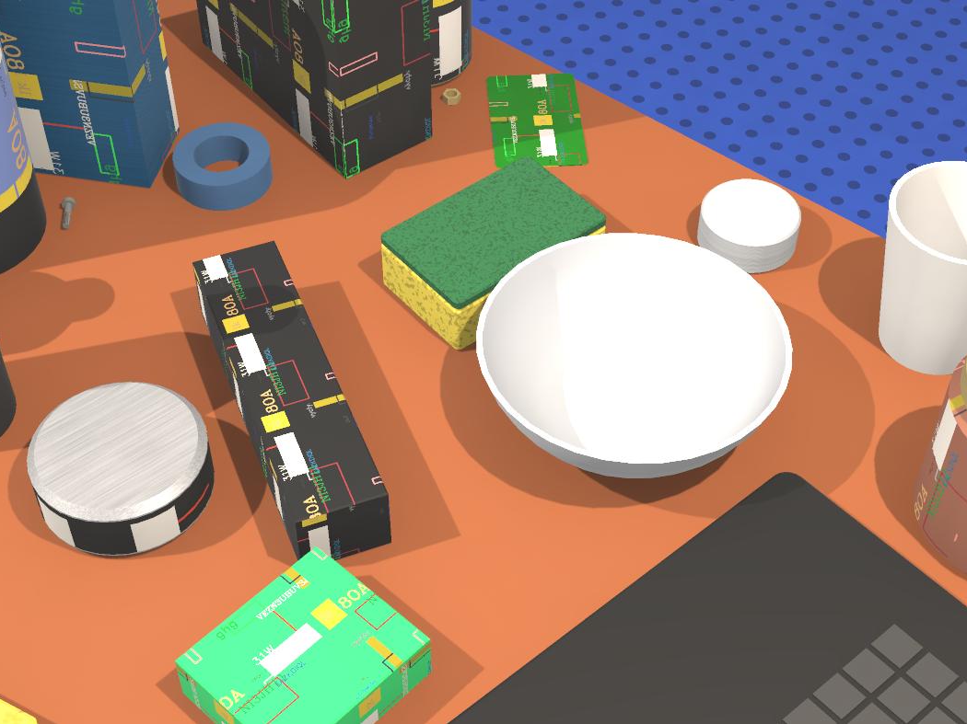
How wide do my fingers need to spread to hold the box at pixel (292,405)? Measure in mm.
49 millimetres
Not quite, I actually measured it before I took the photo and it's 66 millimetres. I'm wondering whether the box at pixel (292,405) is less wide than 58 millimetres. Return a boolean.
False
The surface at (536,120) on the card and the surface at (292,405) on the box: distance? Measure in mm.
390 millimetres
